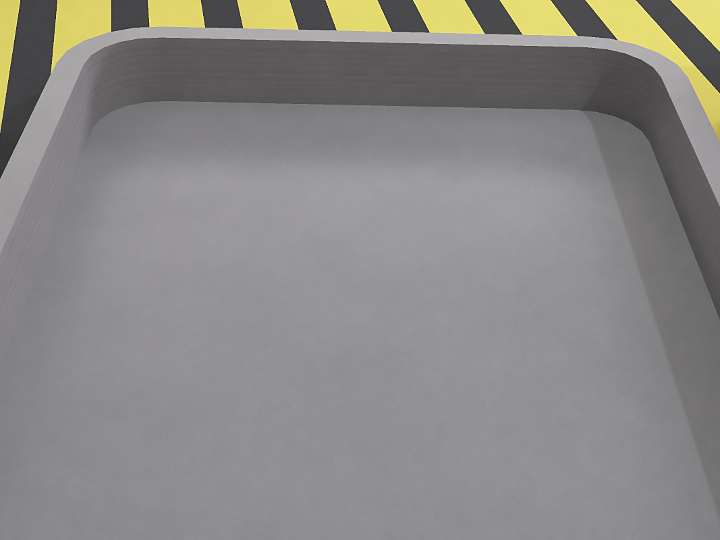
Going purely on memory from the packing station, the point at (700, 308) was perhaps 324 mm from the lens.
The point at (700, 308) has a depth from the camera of 271 mm.
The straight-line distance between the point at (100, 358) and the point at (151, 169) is 78 mm.
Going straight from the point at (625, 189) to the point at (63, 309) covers 148 mm.
